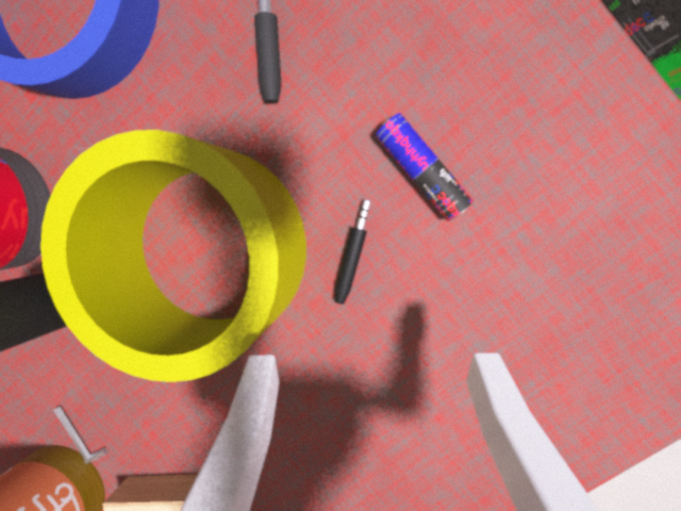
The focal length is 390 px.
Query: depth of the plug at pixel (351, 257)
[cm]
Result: Maybe 17.9 cm.
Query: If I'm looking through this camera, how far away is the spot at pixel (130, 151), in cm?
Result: The camera is 14.3 cm from the spot at pixel (130, 151).
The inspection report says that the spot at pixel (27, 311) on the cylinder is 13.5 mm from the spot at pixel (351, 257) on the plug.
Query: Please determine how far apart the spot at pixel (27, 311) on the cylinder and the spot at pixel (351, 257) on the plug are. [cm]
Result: That 13.5 mm doesn't fit this picture. I'd estimate 13.5 cm.
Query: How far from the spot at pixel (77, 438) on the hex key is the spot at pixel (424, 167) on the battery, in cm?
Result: My estimate is 23.9 cm.
